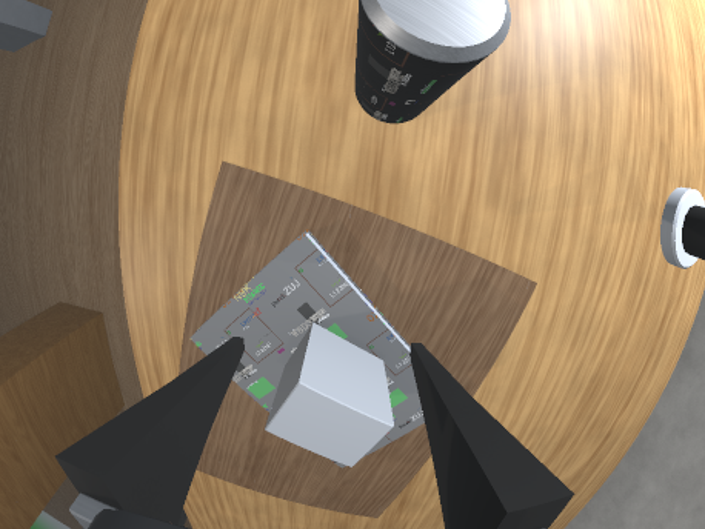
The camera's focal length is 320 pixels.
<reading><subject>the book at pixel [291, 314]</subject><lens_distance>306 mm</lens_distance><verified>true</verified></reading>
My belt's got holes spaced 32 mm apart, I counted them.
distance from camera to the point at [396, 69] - 142 mm.
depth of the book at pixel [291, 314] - 306 mm.
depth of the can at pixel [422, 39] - 108 mm.
